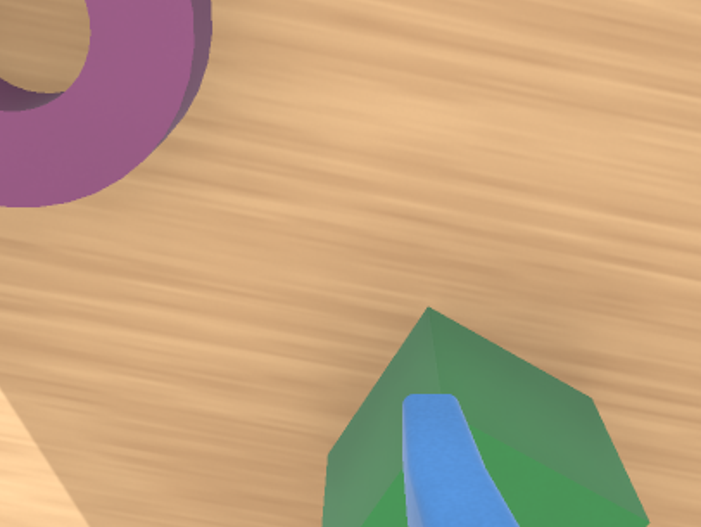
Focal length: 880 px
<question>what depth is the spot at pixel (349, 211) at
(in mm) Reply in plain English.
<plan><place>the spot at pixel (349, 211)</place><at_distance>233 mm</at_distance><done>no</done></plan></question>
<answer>The depth is 189 mm.</answer>
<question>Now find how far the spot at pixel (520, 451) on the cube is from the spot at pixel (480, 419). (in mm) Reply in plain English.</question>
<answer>Around 9 mm.</answer>
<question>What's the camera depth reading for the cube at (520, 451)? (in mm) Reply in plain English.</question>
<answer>It's 158 mm away.</answer>
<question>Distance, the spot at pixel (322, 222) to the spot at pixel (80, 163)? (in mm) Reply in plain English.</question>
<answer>That's roughly 52 mm.</answer>
